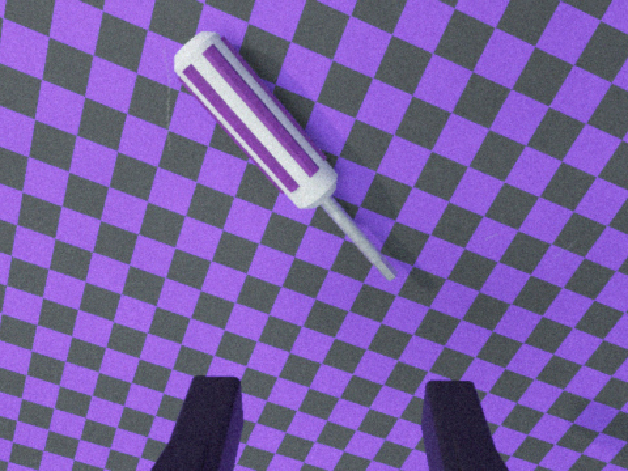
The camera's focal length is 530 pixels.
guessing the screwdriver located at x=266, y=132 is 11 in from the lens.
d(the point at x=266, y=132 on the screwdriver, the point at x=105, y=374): 5 in
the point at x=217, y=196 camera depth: 8 in
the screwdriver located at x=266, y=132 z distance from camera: 7 in
